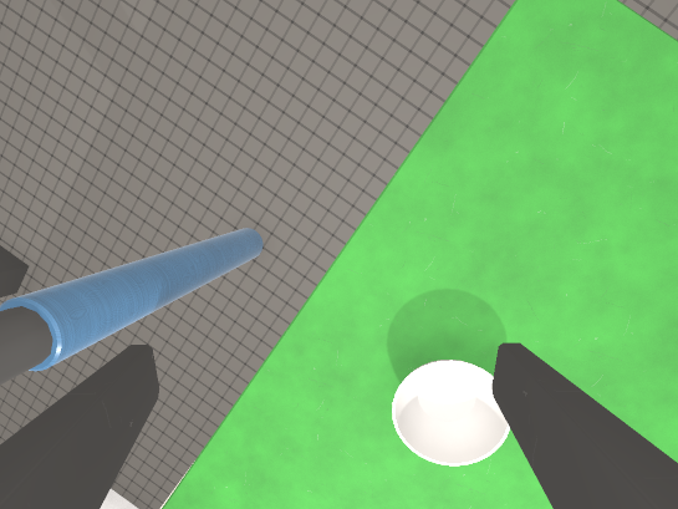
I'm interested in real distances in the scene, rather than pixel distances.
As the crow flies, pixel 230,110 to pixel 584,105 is 92.2cm.
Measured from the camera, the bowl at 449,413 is 41.1cm away.
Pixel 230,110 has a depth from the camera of 108cm.
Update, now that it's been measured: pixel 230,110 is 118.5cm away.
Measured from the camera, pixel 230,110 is 118.5cm away.
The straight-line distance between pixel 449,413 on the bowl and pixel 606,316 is 19.1cm.
